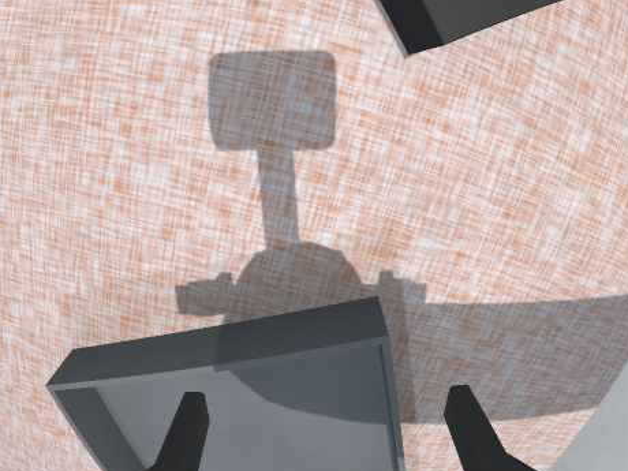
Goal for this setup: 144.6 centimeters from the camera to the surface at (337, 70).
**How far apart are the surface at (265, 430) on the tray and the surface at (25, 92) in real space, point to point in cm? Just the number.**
25.2

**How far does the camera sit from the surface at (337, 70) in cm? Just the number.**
18.9

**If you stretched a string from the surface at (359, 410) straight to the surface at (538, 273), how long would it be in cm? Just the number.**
13.7

